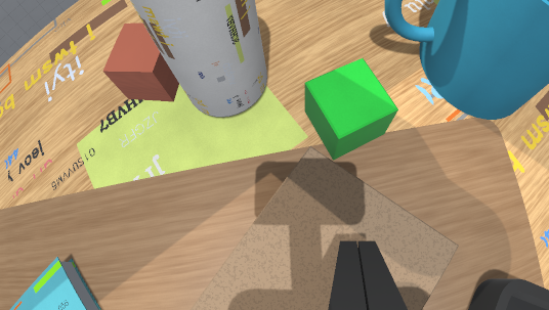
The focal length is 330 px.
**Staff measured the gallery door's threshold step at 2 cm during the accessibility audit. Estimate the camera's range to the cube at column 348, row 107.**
16.1 cm

